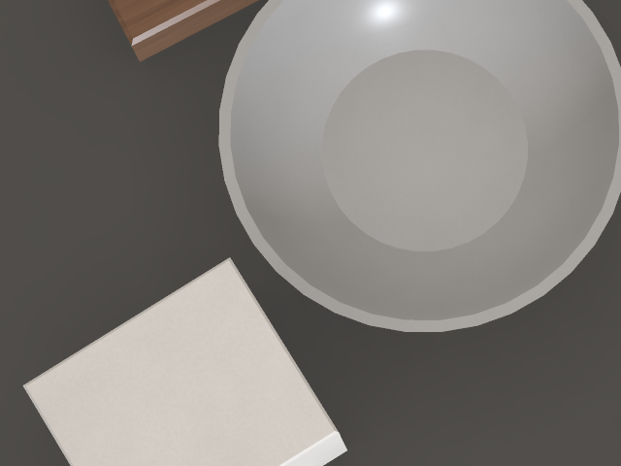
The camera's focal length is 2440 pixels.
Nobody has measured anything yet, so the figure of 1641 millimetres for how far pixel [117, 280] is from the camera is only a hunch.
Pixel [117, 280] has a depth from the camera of 658 millimetres.
